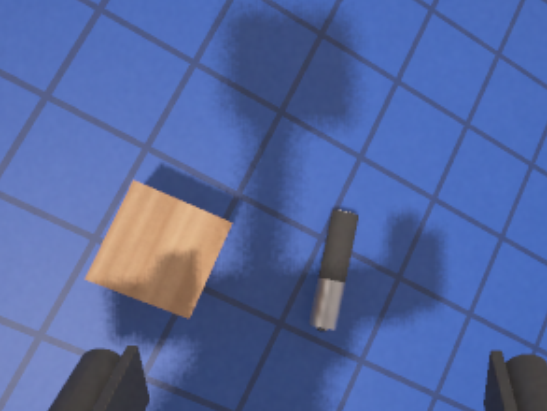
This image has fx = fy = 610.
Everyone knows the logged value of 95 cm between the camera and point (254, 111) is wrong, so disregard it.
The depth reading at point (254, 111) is 23 cm.
